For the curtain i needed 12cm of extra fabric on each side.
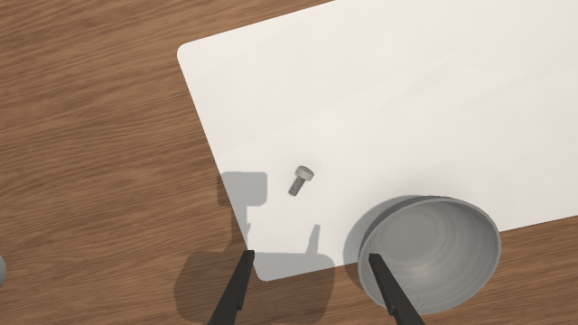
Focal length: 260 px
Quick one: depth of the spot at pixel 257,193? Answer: 29.9cm.
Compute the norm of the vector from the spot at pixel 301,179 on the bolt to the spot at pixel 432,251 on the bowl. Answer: 19.5cm.
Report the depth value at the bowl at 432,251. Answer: 32.1cm.
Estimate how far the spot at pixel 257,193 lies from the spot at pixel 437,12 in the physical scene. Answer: 25.6cm.
